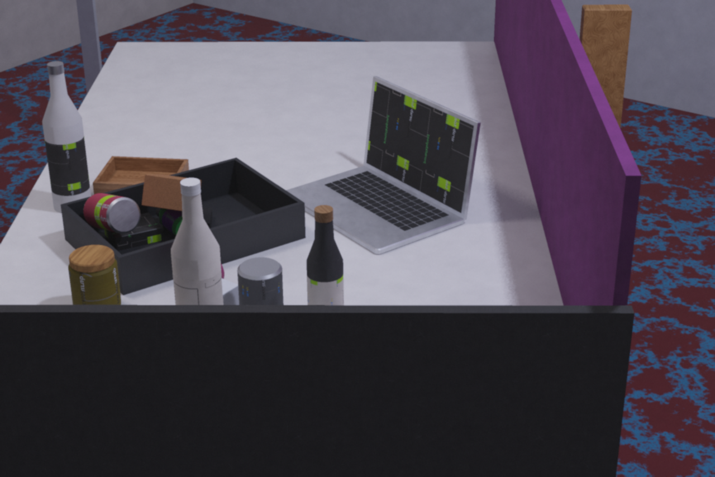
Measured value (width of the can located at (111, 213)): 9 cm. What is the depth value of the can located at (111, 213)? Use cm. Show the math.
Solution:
Real size = 9.0 cm (given)
Edges: (108, 230), (115, 195)
Size in pixels = sqrt((115 - 108)^2 + (230 - 195)^2) = 36 px
Focal length: about 1240 px
Distance from the camera = focal length * real size / size in pixels = 1240 * 9.0 / 36 = 310.0 cm
